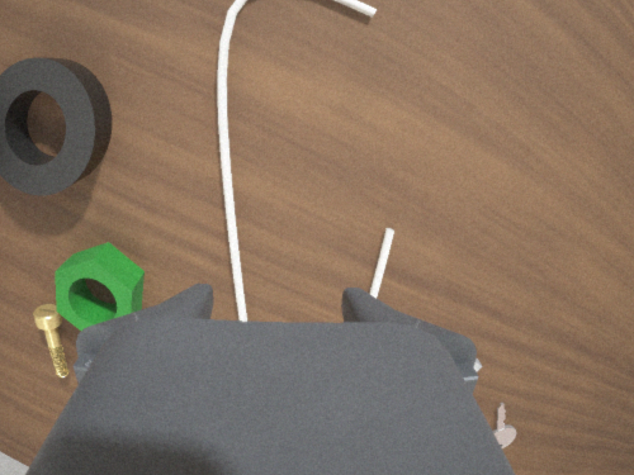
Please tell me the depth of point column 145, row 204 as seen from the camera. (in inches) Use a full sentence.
In camera coordinates, point column 145, row 204 has a depth of 6.9 in.
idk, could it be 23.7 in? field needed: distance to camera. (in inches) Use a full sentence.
Point column 145, row 204 has a depth from the camera of 6.9 in.
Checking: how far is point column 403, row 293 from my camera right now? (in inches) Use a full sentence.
Measured from the camera, point column 403, row 293 is 8.1 in away.
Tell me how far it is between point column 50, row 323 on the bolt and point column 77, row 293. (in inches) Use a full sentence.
A string stretched from point column 50, row 323 on the bolt to point column 77, row 293 would measure 1 in.
